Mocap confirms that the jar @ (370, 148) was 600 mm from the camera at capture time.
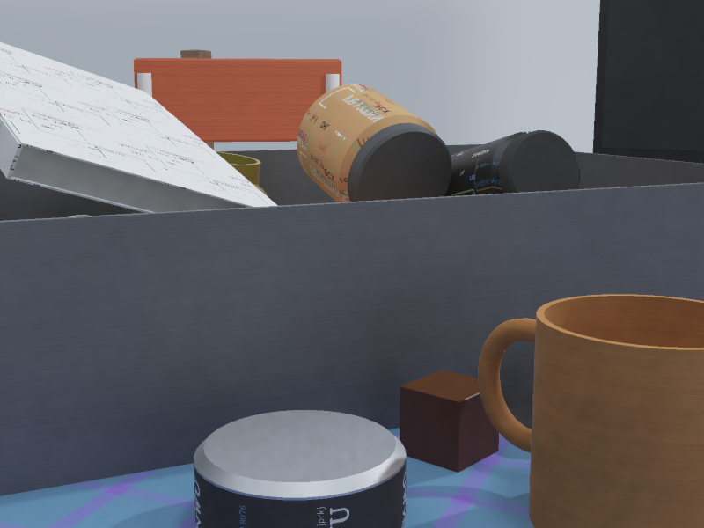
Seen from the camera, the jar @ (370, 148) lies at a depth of 600 mm.
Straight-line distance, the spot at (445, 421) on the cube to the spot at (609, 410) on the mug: 101 mm.
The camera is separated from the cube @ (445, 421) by 396 mm.
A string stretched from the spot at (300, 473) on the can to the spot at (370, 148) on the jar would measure 321 mm.
